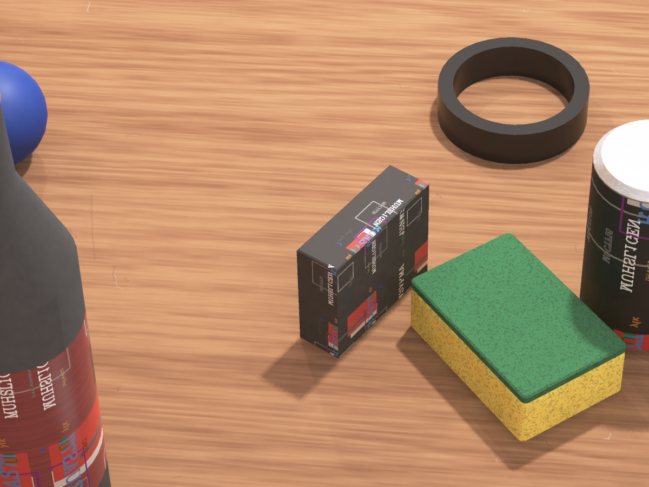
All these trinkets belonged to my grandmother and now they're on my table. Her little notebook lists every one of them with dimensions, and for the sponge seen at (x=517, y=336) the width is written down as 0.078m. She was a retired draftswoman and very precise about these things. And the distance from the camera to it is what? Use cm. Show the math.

Actual size ≈ 7.8 cm (given)
Endpoints: (464, 382), (566, 286)
Size in the image = √((566 − 464)² + (382 − 286)²) = 140 px
Focal length ≈ 2070 px
Distance from the camera = focal length × actual size ÷ size in the image = 2070 × 7.8 ÷ 140 = 115.3 cm
